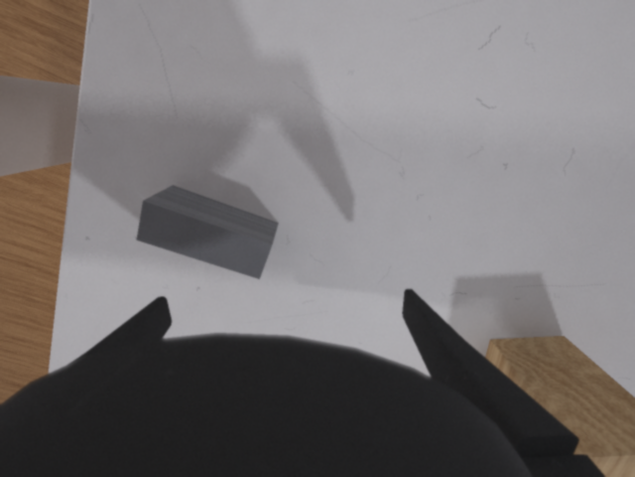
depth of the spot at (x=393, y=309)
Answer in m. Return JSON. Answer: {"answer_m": 0.155}
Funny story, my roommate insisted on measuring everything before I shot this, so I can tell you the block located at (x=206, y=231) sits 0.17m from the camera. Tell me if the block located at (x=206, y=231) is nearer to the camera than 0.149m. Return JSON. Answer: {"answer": false}
